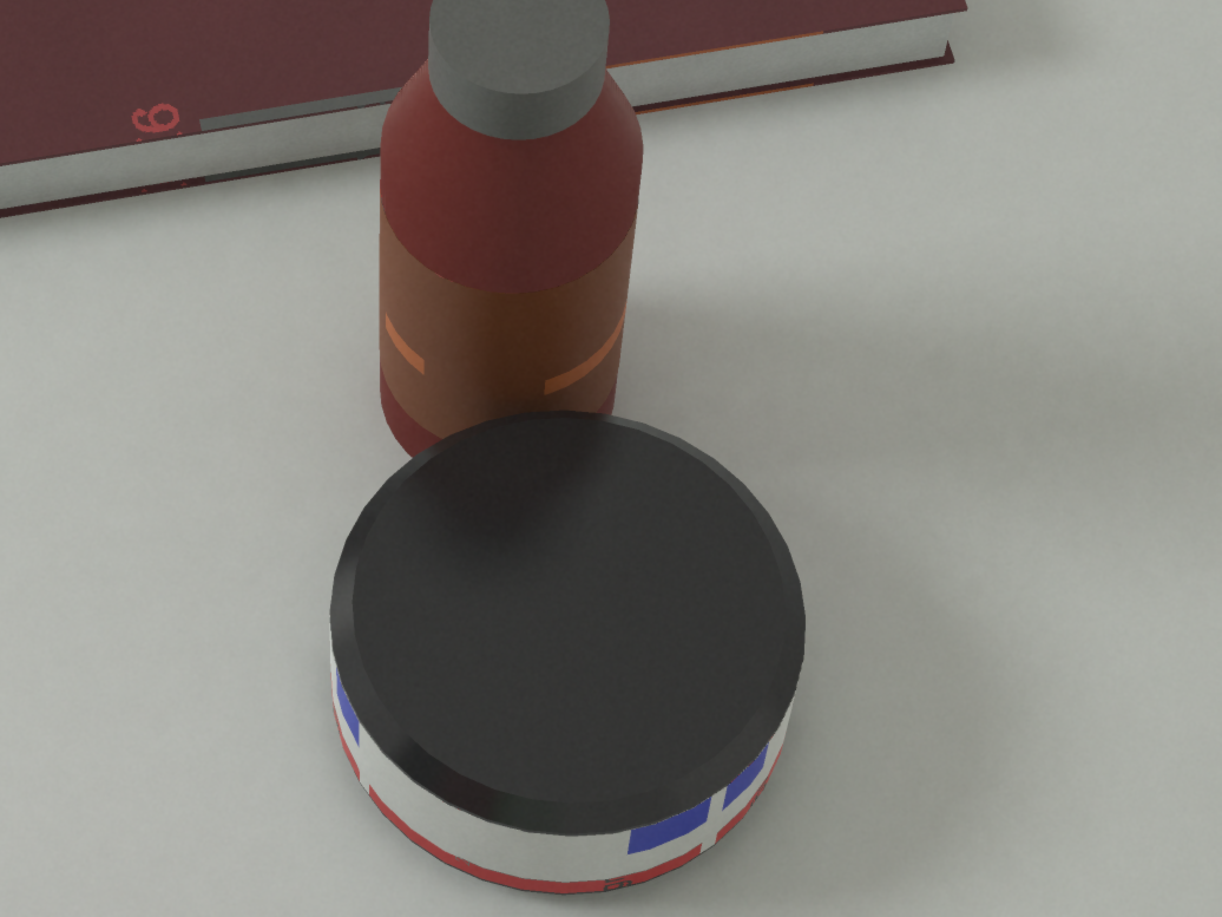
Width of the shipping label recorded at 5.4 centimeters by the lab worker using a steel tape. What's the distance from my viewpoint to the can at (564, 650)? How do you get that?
True size: about 8.4 cm
Endpoints: (330, 652), (803, 652)
Apparent size = 803 - 330 = 473 px
Focal length: about 3400 px
Distance = focal length * true size / apparent size = 3400 * 8.4 / 473 = 60.4 cm
